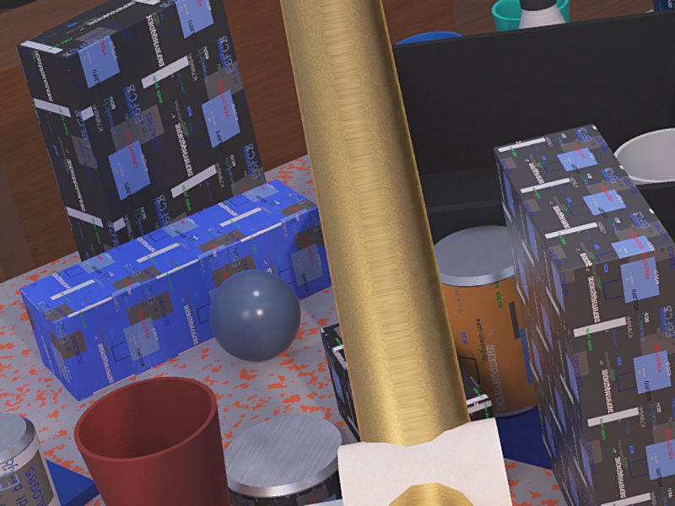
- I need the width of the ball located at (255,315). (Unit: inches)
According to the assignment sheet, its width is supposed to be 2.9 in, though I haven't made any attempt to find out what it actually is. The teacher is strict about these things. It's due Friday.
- 2.6 in
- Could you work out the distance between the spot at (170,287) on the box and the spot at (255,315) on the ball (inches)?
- 3.2 in
